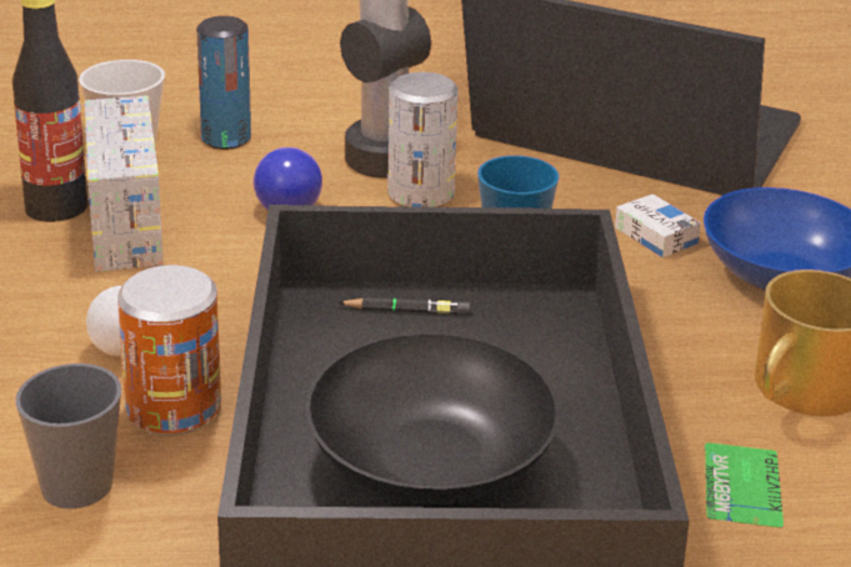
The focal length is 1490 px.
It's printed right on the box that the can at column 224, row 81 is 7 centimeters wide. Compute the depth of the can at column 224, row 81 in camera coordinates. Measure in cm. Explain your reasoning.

Physical size = 7.0 cm (given)
Opposite edges: (199, 83), (249, 81)
Apparent size = sqrt((249 - 199)^2 + (83 - 81)^2) = 50 px
Distance from the camera = focal length * physical size / apparent size = 1490 * 7.0 / 50 = 208.6 cm
